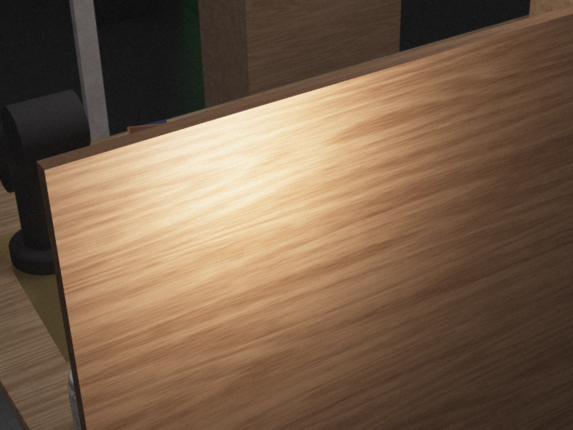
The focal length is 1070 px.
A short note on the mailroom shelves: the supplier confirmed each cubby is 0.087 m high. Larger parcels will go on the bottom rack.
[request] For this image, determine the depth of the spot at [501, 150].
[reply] 1.3 m
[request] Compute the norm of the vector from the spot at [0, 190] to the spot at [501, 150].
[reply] 1.1 m
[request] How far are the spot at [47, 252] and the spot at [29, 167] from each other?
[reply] 0.2 m
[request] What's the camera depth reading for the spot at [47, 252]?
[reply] 1.8 m
